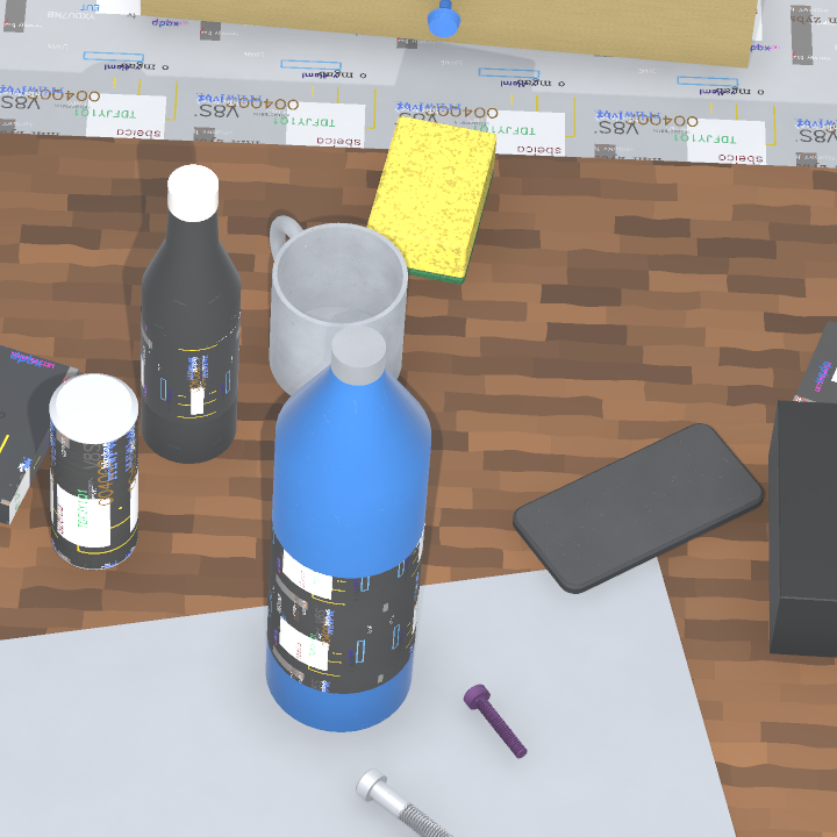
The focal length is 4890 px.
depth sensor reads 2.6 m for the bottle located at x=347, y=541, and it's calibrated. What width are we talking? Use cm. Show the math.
Distance from the camera = 260.0 cm (your figure)
Opposite edges: (271, 525), (423, 532)
Apparent size = √((423 − 271)² + (532 − 525)²) = 152 px
Real size = distance from the camera × apparent size ÷ focal length = 260.0 × 152 ÷ 4890 = 8.1 cm
